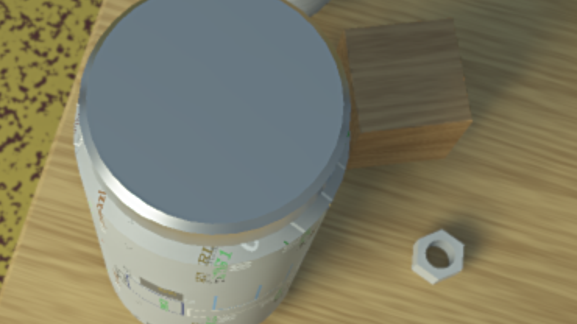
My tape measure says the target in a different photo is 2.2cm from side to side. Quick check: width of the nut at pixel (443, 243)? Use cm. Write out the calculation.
Depth ≈ 36.8 cm
Endpoints: (412, 267), (462, 246)
Size in the image = √((462 - 412)² + (267 - 246)²) = 54 px
Focal length ≈ 1030 px
Physical size = depth · size in the image / focal length = 36.8 · 54 / 1030 = 1.9 cm
